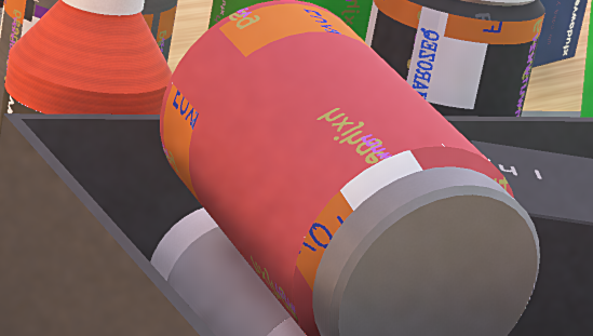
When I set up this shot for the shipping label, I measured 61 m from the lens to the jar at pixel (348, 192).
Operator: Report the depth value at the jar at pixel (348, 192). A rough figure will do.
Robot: That 61 m doesn't fit this picture. I'd estimate 61 cm.
